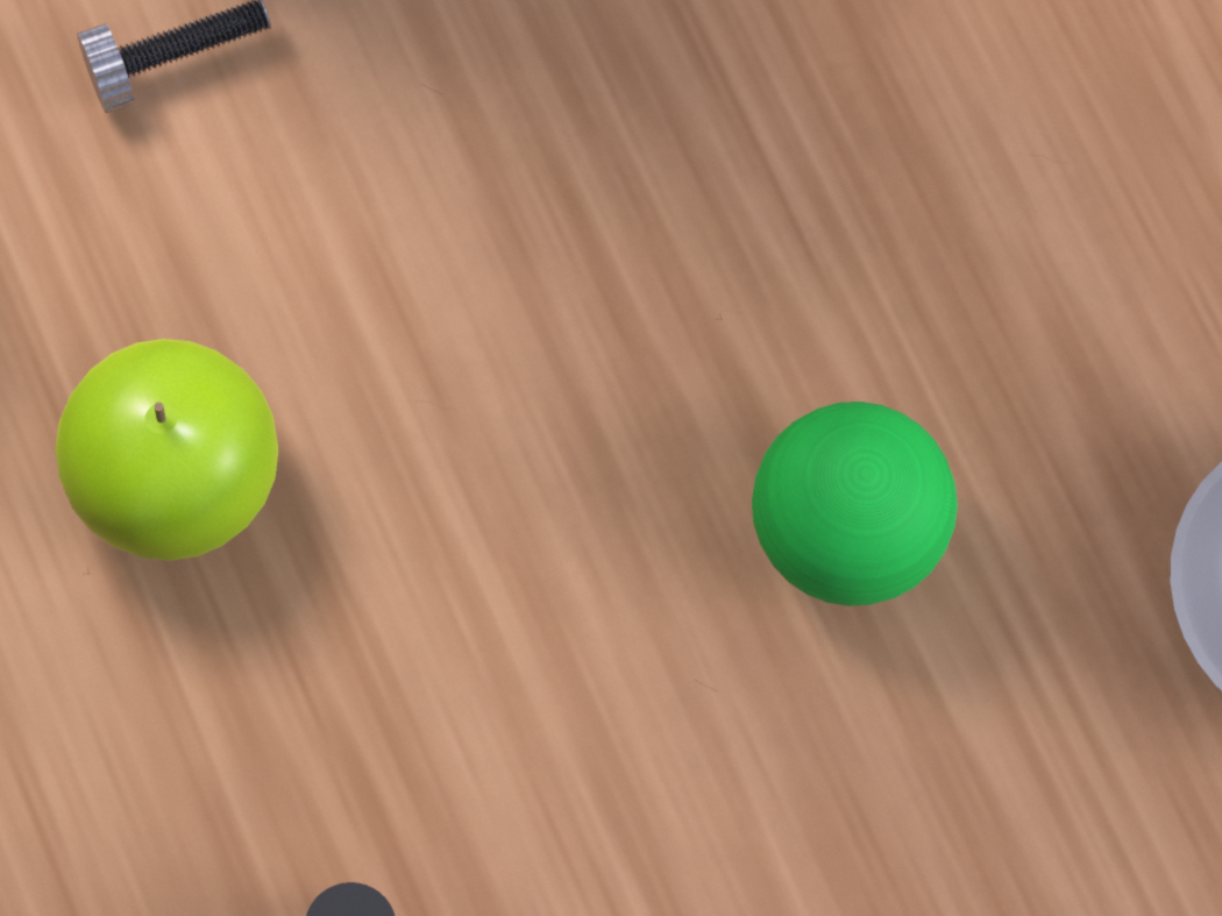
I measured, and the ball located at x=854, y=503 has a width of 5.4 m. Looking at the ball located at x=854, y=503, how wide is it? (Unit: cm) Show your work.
5.4 m can't be right, so I'll go by the picture.
Depth ≈ 100.4 cm
Edge pixels: (758, 535), (950, 471)
Size in the image = sqrt((950 - 758)^2 + (535 - 471)^2) = 202 px
Focal length ≈ 3750 px
Physical size = depth * size in the image / focal length = 100.4 * 202 / 3750 = 5.4 cm
